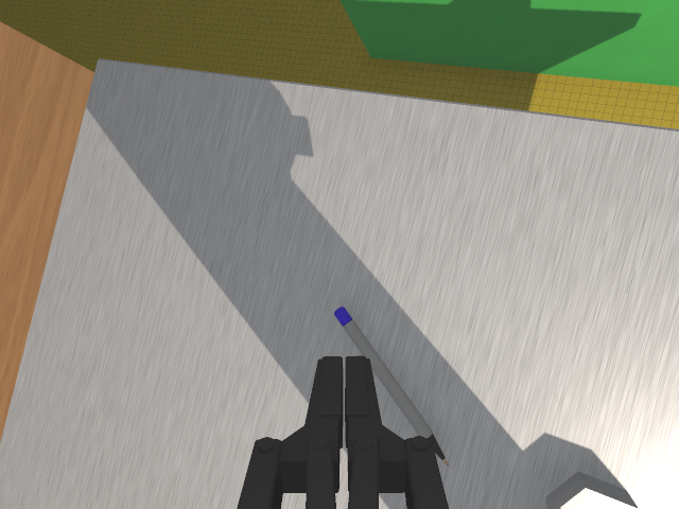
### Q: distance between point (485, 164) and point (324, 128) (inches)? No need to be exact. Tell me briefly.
roughly 4in

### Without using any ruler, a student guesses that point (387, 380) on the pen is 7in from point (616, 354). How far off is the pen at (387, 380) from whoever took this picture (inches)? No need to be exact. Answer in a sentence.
It's roughly 10in from the lens.

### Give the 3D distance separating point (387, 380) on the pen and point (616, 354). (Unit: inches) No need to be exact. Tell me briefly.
Around 5in.

